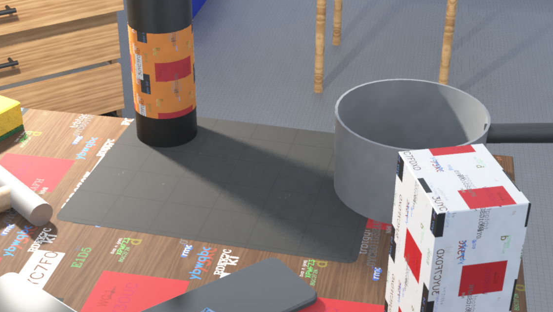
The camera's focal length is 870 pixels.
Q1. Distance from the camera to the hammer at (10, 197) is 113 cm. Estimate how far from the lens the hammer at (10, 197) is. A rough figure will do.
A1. 113 cm

